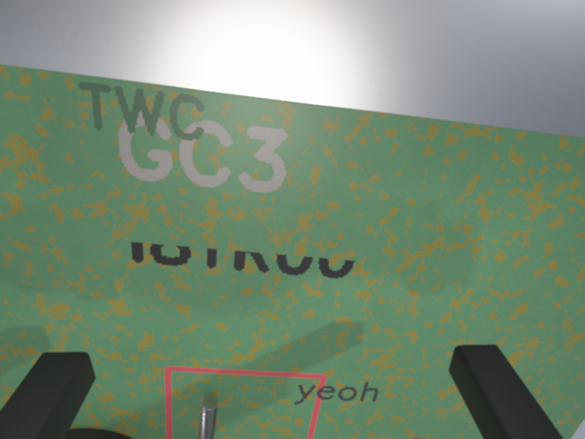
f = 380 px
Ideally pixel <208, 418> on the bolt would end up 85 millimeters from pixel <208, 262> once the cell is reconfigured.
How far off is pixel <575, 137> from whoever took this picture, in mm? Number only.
110
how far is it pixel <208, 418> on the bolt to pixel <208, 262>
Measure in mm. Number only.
65
